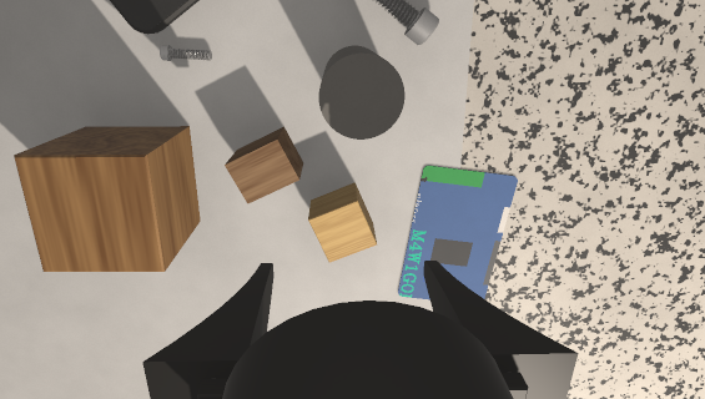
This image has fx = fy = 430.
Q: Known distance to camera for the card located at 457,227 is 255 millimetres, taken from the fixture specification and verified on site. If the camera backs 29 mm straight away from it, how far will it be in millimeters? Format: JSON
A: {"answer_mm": 284}
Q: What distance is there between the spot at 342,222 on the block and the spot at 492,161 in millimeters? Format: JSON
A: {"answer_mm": 91}
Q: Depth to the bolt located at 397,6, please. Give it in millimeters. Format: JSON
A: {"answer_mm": 197}
